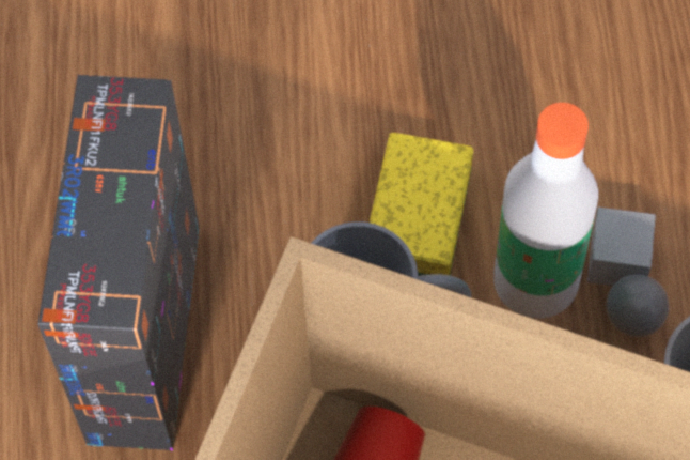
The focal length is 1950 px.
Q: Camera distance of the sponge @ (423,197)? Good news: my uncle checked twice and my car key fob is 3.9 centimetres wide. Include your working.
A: Physical size: about 6.1 cm
Edges: (375, 197), (461, 214)
Size in pixels = sqrt((461 - 375)^2 + (214 - 197)^2) = 88 px
Depth = focal length * physical size / size in pixels = 1950 * 6.1 / 88 = 135.2 cm
